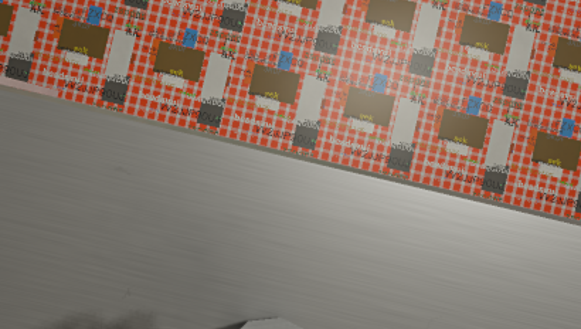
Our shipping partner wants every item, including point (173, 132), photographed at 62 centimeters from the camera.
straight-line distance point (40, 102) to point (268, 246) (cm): 10.4
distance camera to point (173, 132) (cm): 16.7
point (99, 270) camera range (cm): 16.6
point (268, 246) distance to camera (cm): 17.8
